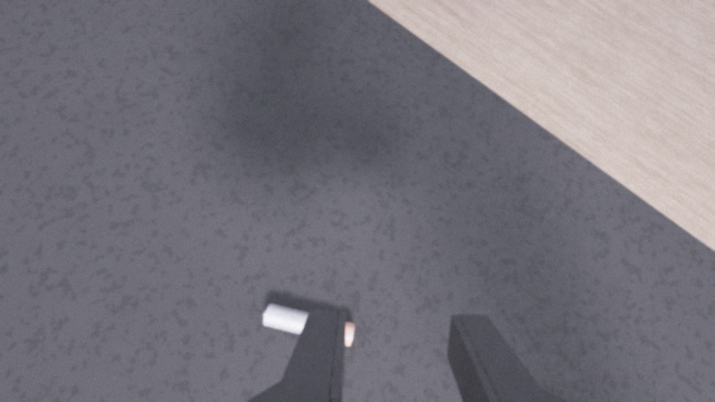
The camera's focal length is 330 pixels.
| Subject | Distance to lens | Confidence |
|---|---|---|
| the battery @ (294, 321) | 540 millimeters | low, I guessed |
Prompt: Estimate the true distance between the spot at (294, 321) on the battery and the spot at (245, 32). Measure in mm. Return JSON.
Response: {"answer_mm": 208}

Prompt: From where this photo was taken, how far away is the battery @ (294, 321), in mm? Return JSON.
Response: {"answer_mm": 160}

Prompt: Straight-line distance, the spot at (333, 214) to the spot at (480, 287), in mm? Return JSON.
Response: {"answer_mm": 93}

